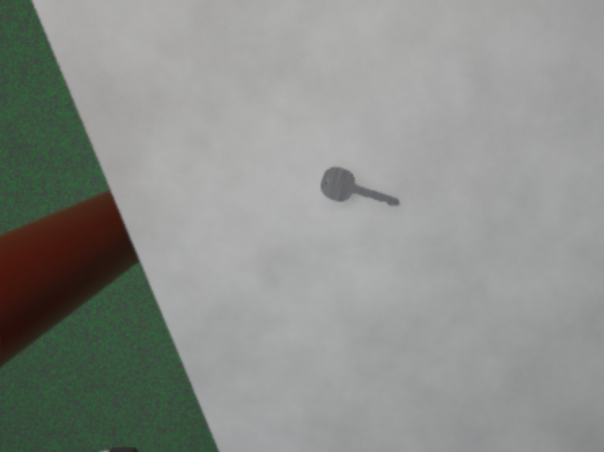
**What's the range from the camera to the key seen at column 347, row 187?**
14.1 inches

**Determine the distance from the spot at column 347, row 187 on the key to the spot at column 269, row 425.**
7.8 inches

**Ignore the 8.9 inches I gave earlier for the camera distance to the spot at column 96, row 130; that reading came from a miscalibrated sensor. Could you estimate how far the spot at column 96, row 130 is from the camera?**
14.8 inches

